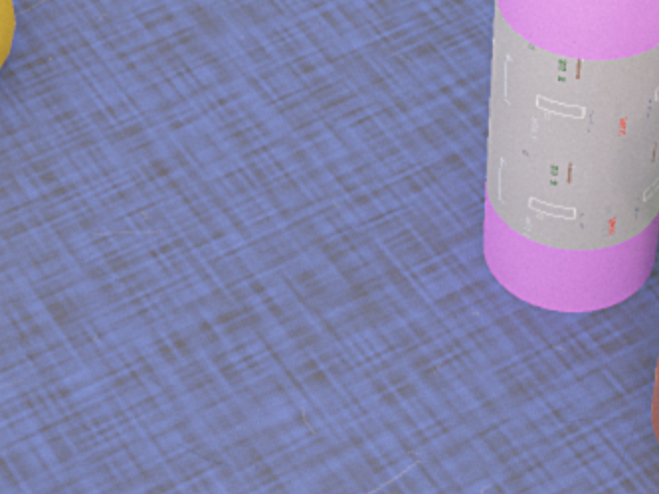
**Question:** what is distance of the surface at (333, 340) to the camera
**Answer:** 102.8 centimetres

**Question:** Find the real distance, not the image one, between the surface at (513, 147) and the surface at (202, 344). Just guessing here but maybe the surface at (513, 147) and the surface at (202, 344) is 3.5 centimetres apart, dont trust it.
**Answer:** 16 centimetres

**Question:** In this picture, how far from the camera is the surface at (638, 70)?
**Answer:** 93.4 centimetres

